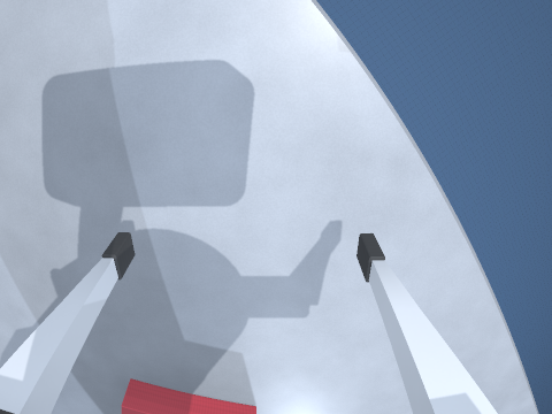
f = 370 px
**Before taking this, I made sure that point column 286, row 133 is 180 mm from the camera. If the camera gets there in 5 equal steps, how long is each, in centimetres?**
3.6 cm

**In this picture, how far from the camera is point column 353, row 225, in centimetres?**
20.2 cm

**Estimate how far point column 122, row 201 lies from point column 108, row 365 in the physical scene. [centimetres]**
14.6 cm

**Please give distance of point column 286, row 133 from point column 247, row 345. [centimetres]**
14.6 cm

